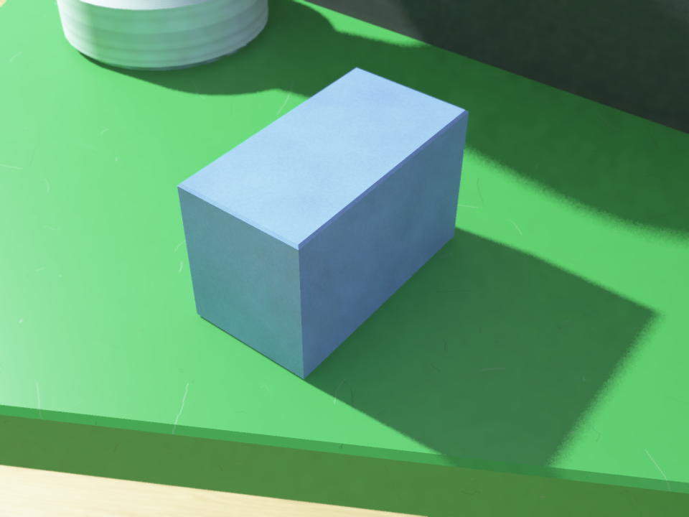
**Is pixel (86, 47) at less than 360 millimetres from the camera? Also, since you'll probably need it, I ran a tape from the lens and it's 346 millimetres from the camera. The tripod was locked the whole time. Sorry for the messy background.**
Yes.

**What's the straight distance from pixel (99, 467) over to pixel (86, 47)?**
Straight line: 185 millimetres.

